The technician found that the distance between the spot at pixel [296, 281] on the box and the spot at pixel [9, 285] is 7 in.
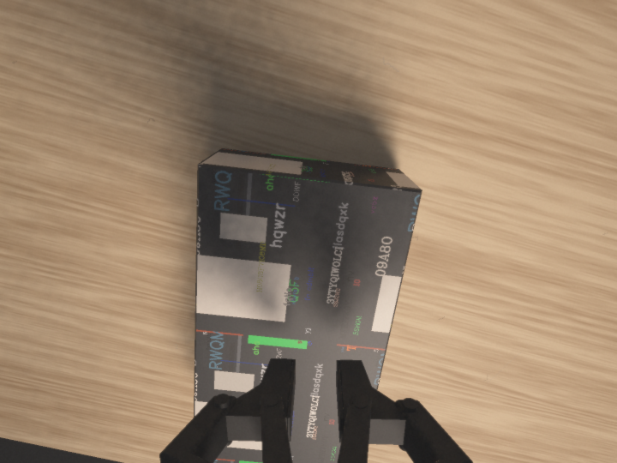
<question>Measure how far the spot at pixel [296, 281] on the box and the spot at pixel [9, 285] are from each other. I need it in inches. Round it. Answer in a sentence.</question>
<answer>The distance from the spot at pixel [296, 281] on the box to the spot at pixel [9, 285] is 7 in.</answer>
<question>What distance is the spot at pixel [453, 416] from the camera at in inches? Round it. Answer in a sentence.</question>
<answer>The distance between the lens and the spot at pixel [453, 416] is 10 in.</answer>
